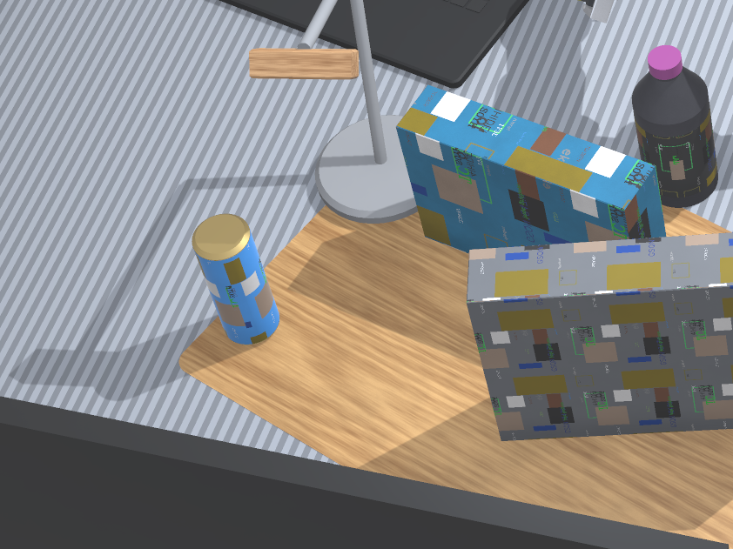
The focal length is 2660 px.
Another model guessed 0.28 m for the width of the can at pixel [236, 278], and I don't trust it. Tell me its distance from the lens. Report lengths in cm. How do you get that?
Actual span ≈ 5.1 cm
Edge pixels: (209, 288), (263, 269)
Span in the image = √((263 − 209)² + (288 − 269)²) = 57 px
Distance = focal length × actual span ÷ span in the image = 2660 × 5.1 ÷ 57 = 238.0 cm
